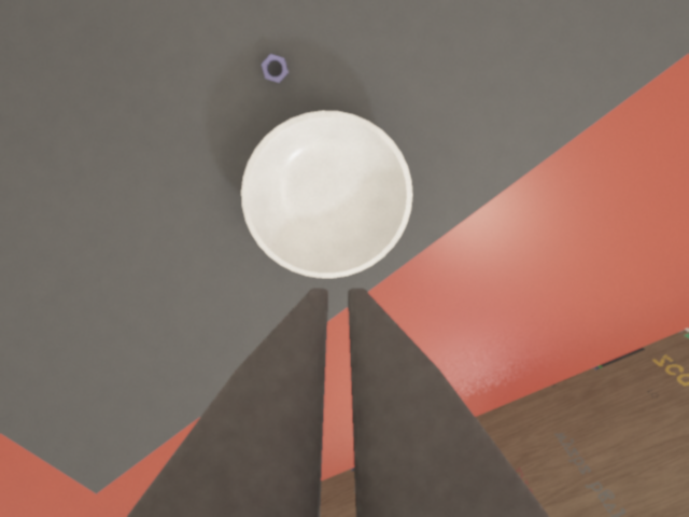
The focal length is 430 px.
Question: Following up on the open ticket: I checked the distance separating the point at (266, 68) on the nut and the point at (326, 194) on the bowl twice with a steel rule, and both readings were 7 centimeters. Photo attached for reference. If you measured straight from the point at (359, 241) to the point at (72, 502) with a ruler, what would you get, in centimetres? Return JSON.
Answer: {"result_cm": 29.1}

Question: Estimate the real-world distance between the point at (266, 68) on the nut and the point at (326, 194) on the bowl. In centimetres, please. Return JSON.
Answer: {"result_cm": 7}

